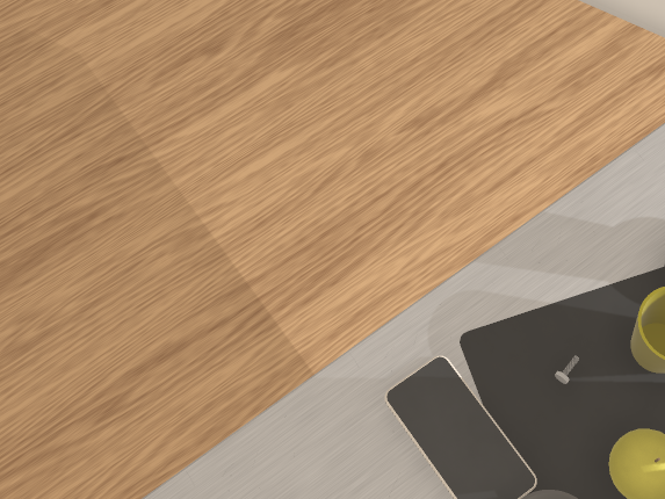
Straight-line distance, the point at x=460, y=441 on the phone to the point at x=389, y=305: 70 centimetres.
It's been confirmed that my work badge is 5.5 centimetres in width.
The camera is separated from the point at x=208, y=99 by 179.2 centimetres.
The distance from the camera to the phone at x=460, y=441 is 93.9 centimetres.
